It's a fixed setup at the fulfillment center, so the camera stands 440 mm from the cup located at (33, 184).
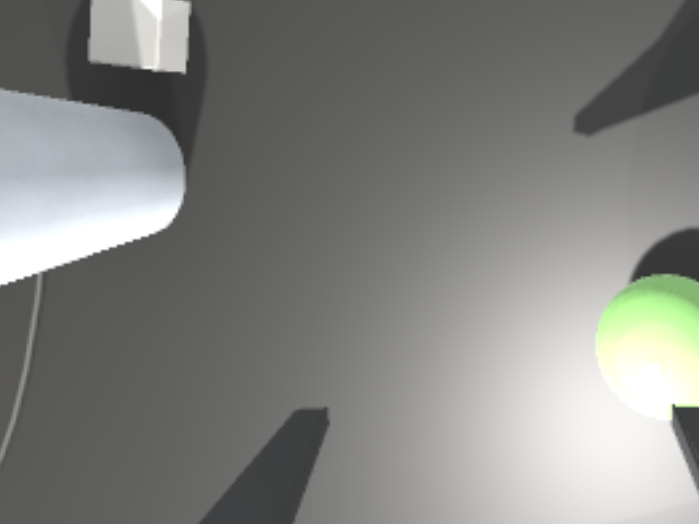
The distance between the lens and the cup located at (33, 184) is 440 mm.
